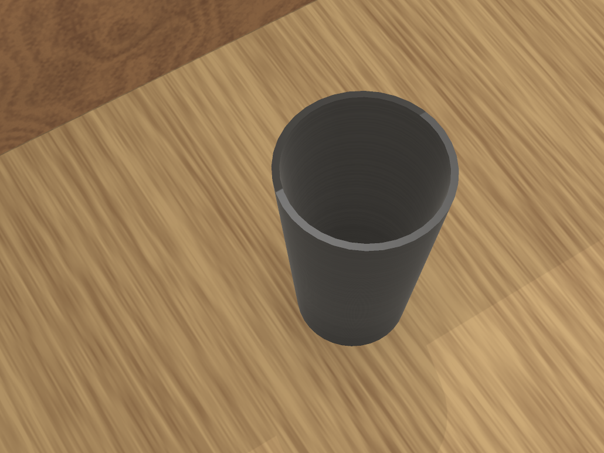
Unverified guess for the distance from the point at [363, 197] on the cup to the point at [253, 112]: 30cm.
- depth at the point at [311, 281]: 48.8cm.
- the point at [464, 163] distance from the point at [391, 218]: 7.7cm.
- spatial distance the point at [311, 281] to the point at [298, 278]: 1.7cm.
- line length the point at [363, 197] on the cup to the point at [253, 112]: 10.2cm.
